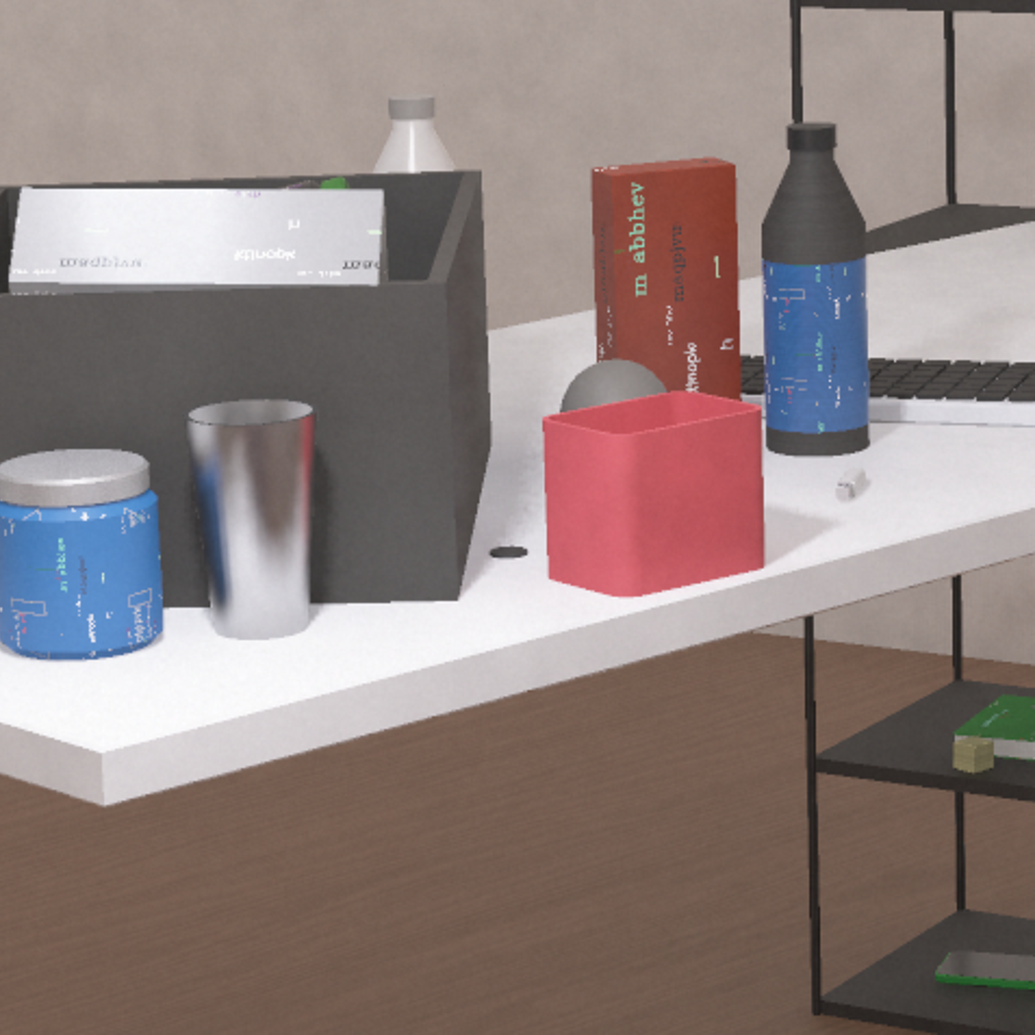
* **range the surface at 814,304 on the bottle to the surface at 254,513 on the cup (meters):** 0.51
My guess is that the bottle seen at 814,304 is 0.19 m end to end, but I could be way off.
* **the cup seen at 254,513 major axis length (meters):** 0.13
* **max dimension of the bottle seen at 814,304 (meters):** 0.2
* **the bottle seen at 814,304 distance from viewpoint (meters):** 2.57
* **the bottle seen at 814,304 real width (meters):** 0.06
